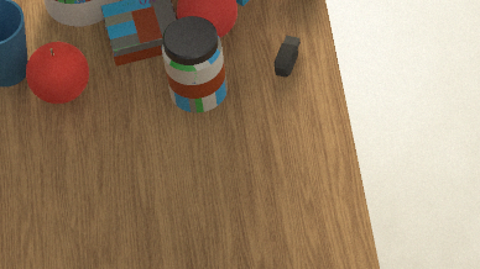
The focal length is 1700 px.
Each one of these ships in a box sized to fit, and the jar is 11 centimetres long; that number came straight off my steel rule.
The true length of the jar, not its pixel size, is 11 centimetres.
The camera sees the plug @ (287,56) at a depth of 189 centimetres.
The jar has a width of 6 centimetres.
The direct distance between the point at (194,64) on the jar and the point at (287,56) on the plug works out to 13 centimetres.
